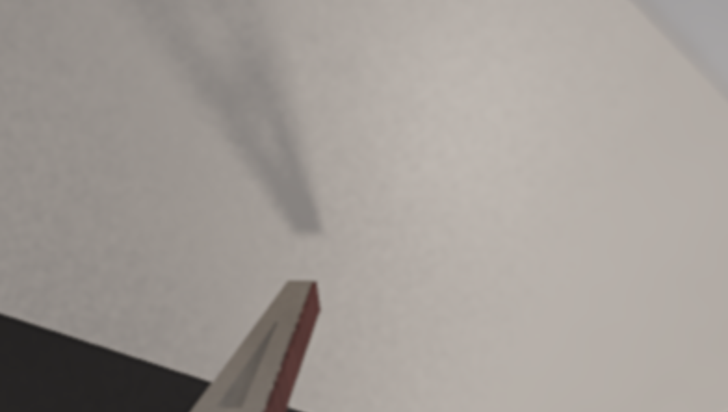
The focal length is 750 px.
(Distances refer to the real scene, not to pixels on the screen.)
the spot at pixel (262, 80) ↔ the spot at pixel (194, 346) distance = 0.069 meters
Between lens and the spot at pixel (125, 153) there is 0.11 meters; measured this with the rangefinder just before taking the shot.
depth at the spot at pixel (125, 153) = 0.11 meters
